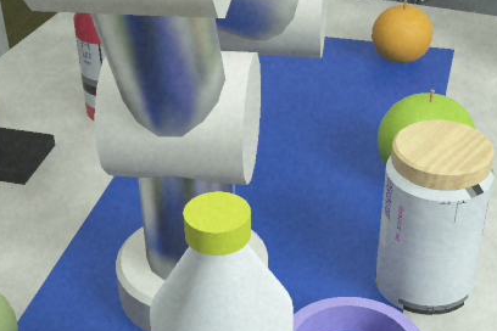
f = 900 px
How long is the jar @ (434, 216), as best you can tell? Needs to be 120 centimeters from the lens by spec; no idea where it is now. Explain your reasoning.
Depth: about 60.0 cm
Edges: (414, 311), (449, 121)
Apparent span = sqrt((449 - 414)^2 + (311 - 121)^2) = 193 px
True span = depth * apparent span / focal length = 60.0 * 193 / 900 = 12.9 cm
